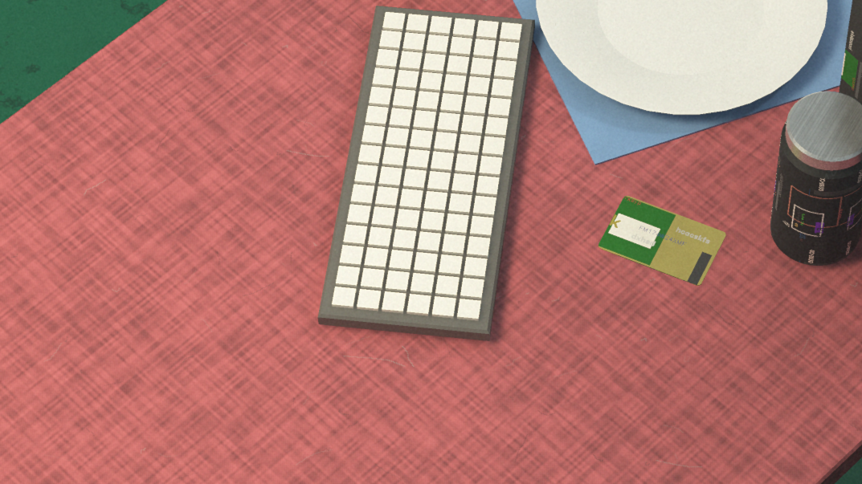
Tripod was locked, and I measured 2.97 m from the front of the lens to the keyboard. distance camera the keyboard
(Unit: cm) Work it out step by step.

Depth: about 297.0 cm (your figure)
There's nothing to calculate: the depth is 297.0 cm.
